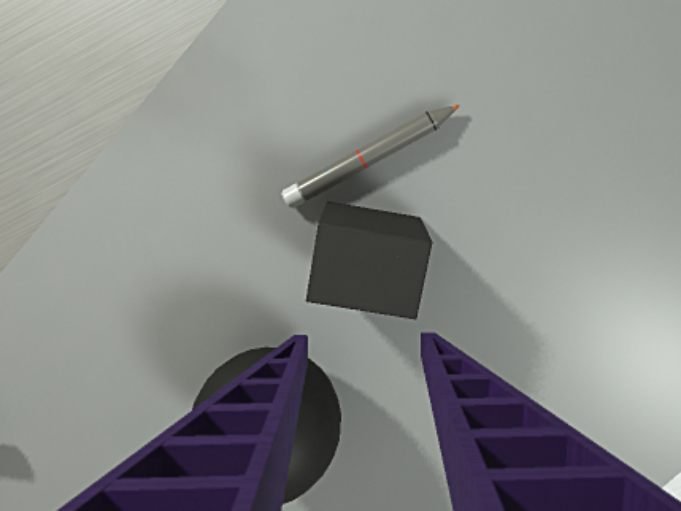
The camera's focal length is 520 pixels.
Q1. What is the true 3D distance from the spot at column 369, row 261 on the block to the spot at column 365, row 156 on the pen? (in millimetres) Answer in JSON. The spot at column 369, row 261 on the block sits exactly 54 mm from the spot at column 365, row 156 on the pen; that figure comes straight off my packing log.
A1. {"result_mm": 54}

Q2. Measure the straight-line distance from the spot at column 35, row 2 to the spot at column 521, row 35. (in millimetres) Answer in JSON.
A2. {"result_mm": 215}

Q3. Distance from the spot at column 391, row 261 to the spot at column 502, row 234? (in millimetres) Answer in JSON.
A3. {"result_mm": 74}

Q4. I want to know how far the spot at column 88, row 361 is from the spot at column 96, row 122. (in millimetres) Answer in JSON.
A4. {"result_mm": 119}

